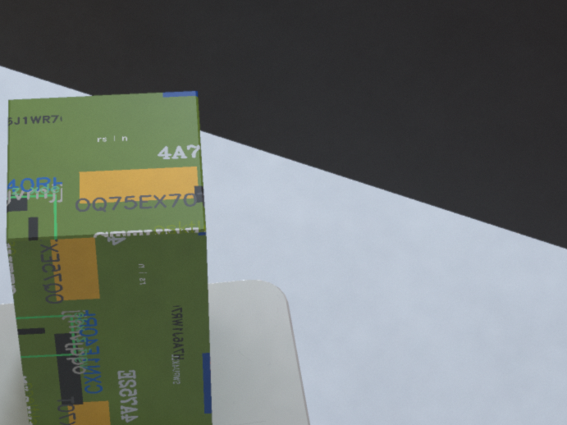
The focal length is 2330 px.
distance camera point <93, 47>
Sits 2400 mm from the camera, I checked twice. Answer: 2400 mm
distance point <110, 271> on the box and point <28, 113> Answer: 70 mm
